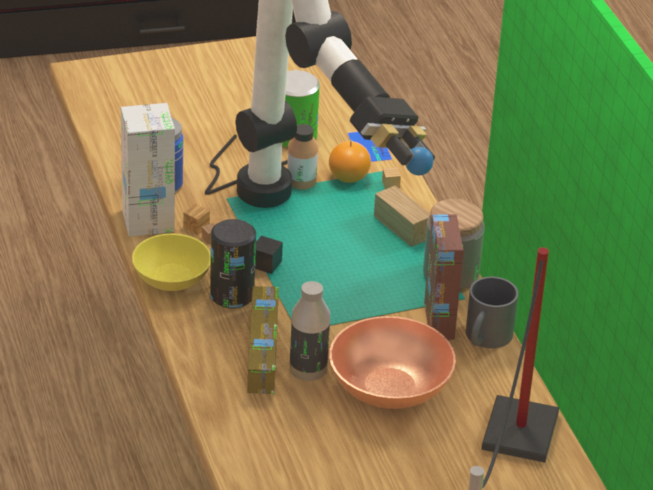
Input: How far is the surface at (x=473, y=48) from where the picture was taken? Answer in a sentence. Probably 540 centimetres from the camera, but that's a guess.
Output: The camera sees the surface at (x=473, y=48) at a depth of 521 centimetres.
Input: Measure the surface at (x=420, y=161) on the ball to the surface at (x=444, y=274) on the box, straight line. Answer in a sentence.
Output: Taking depth into account, the surface at (x=420, y=161) on the ball and the surface at (x=444, y=274) on the box are 19 centimetres apart.
